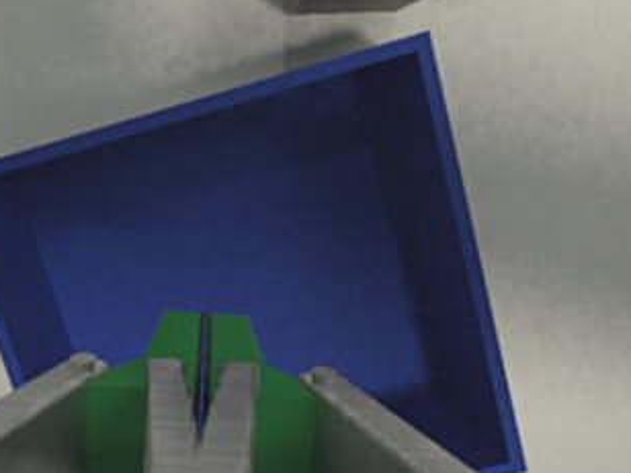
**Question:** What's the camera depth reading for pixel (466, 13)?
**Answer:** Roughly 27.5 cm from the viewpoint.

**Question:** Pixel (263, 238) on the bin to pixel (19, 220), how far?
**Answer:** Roughly 10.2 cm.

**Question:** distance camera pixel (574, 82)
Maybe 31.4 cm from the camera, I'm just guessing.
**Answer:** Roughly 28.8 cm from the viewpoint.

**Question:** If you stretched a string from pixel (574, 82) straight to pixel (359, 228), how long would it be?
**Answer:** About 10.5 cm, straight-line.

